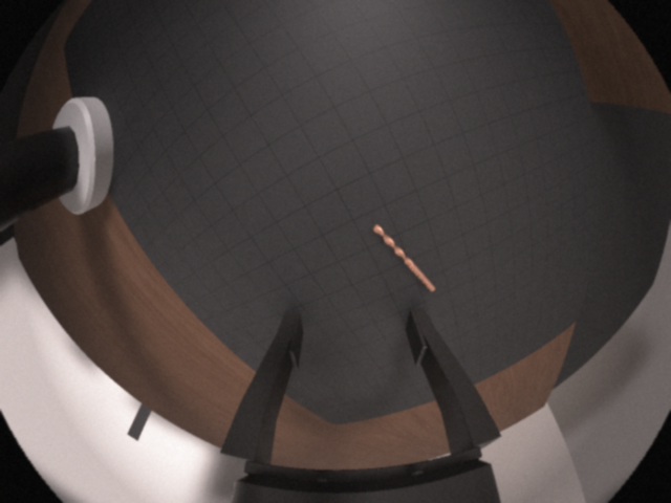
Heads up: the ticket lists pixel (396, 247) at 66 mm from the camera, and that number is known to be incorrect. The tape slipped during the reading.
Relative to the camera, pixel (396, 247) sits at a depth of 122 mm.
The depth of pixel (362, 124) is 95 mm.
